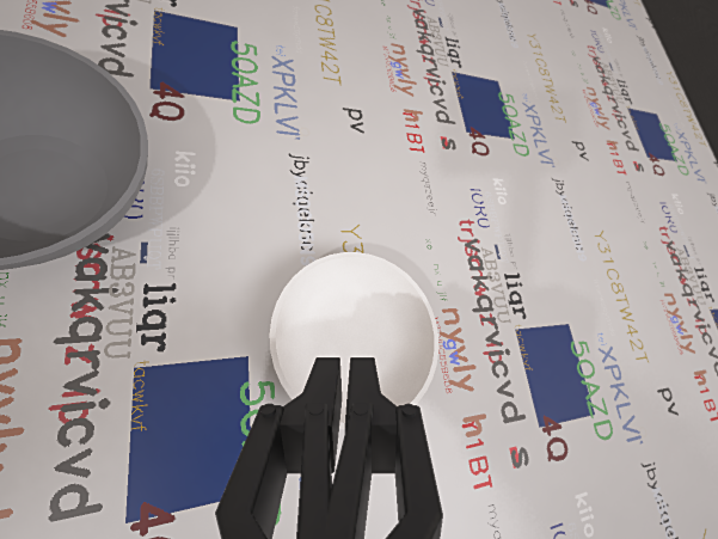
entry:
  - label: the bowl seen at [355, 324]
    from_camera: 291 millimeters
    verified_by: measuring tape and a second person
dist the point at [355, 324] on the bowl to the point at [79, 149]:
251 millimeters.
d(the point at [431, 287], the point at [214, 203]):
208 millimeters.
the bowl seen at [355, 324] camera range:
291 millimeters.
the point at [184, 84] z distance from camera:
320 millimeters.
